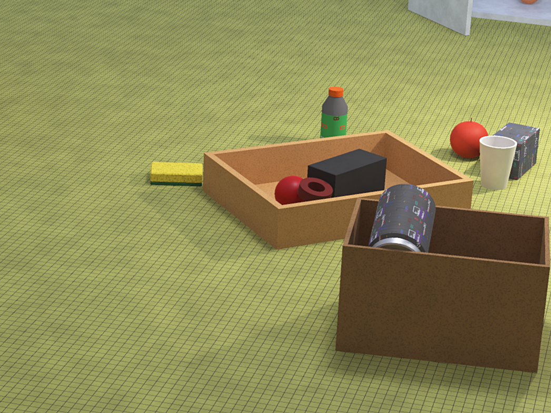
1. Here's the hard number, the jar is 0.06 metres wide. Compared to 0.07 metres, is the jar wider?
no
